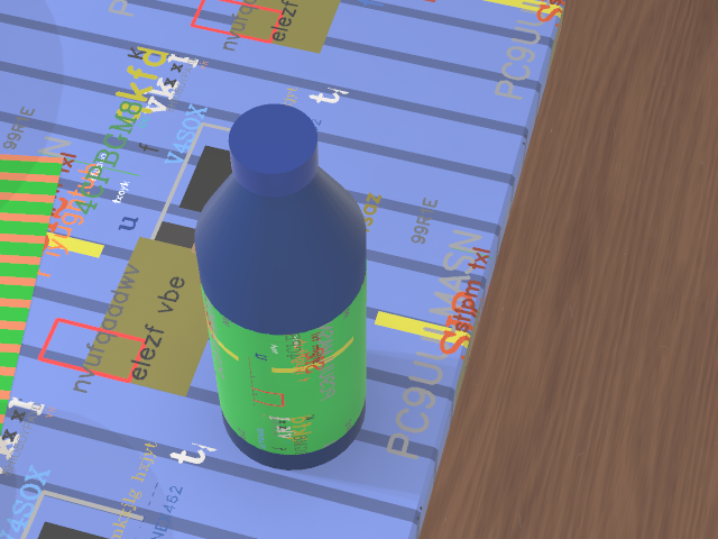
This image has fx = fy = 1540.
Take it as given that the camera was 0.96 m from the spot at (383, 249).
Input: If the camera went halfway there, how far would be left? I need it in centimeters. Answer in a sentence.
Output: Going by the figure you gave, it's 48 centimetres.
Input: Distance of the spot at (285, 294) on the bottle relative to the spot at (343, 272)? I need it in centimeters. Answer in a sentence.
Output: I get 3.1 centimetres.
